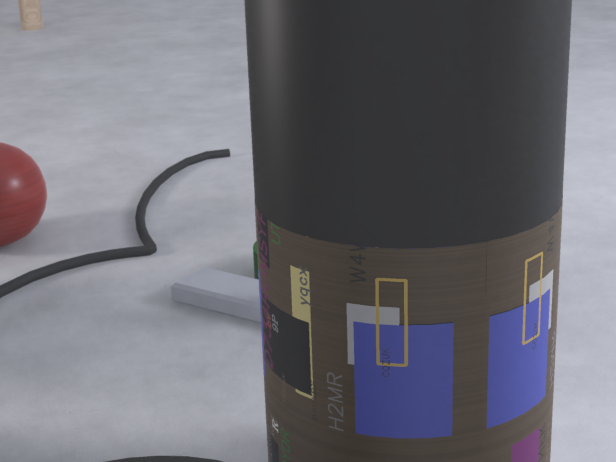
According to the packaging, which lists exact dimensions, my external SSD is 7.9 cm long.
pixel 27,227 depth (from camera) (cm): 72.1
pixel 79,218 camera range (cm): 78.1
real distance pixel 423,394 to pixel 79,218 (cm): 51.8
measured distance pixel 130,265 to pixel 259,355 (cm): 15.2
